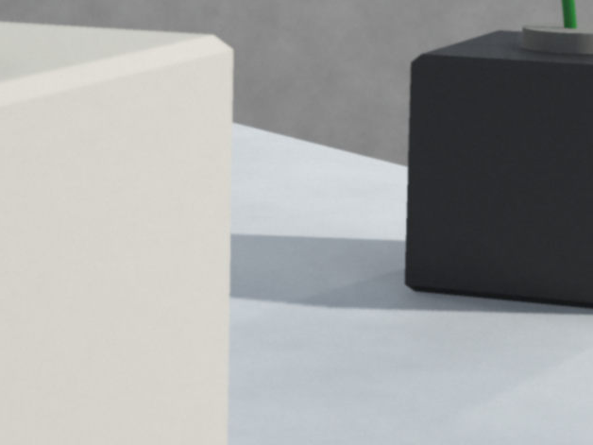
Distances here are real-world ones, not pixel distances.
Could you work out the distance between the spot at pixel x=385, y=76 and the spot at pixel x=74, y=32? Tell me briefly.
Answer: ~3934 mm
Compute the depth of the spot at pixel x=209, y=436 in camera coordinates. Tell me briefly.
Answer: Close to 313 mm.
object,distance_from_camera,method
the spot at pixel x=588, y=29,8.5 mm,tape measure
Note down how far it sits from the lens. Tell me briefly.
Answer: That 8.5 mm doesn't fit this picture. I'd estimate 586 mm.
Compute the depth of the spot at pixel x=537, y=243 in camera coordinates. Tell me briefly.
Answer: Around 565 mm.
